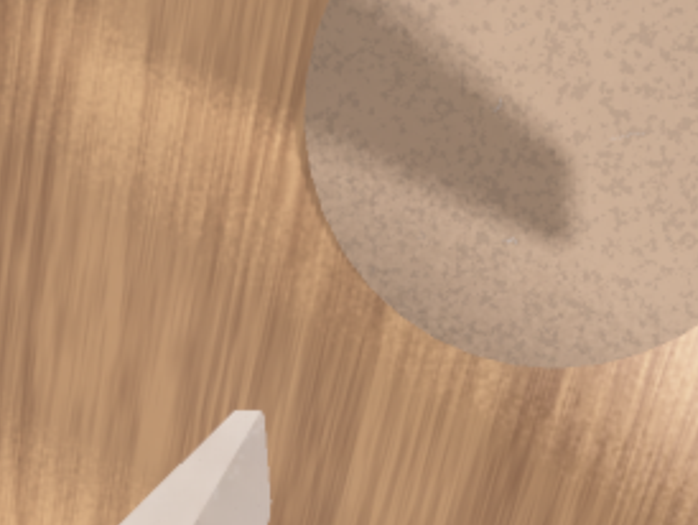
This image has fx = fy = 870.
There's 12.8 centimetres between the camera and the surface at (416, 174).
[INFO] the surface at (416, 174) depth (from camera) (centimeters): 12.8
